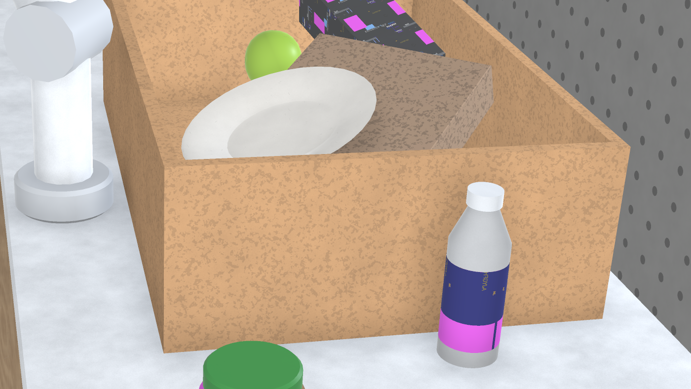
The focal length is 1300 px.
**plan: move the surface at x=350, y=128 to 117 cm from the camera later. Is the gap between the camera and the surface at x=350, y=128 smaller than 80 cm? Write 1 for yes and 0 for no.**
0

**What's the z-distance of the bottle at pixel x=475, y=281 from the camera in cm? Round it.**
106 cm

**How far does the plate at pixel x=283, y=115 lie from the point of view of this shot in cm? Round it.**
122 cm

